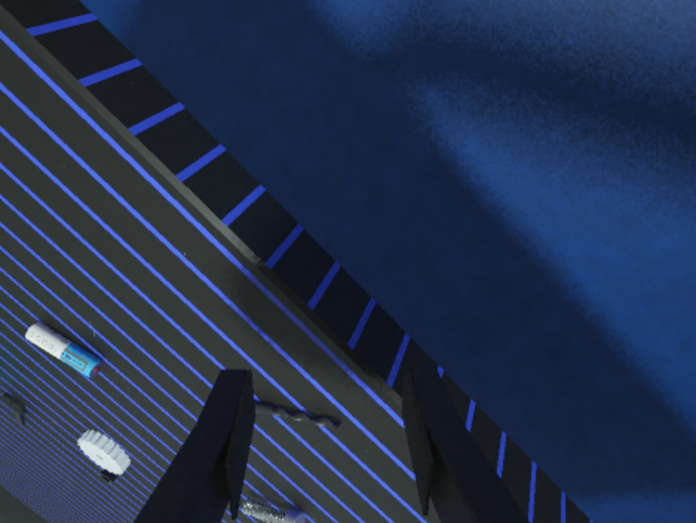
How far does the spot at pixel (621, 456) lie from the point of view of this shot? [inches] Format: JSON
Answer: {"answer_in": 42}
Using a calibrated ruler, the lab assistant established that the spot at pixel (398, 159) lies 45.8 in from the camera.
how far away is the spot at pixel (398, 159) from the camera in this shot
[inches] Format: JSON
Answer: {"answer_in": 45.8}
